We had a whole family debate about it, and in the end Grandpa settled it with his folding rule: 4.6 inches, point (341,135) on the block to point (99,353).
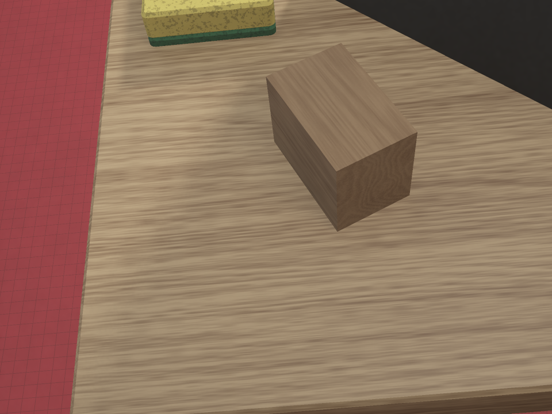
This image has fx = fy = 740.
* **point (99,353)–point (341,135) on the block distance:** 4.6 inches
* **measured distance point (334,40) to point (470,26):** 2.5 inches
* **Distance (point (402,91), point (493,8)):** 2 inches
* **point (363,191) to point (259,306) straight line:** 2.2 inches
